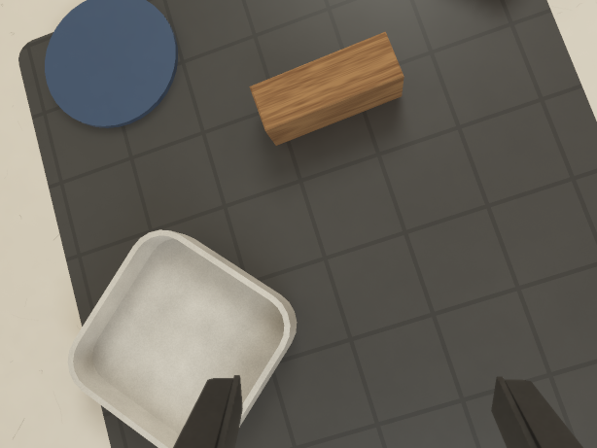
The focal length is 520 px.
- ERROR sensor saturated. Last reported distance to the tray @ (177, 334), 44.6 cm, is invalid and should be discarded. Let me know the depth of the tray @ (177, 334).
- around 30.7 cm
